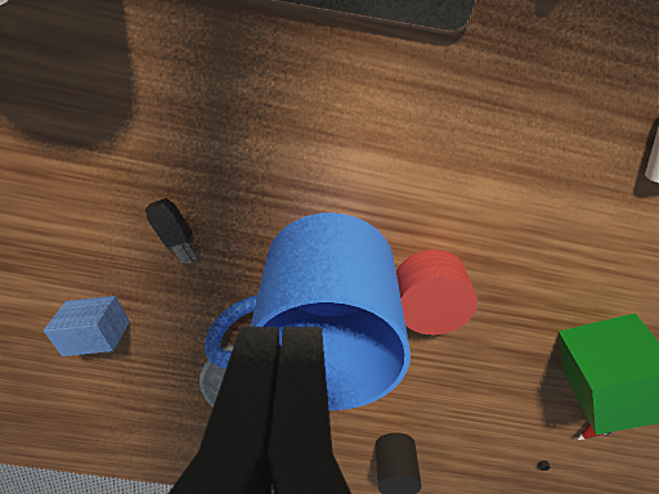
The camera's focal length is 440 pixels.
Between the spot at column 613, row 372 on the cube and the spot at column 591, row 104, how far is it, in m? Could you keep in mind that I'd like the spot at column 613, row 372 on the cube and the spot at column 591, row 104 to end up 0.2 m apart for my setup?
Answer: 0.173
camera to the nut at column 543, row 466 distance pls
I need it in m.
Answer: 0.421
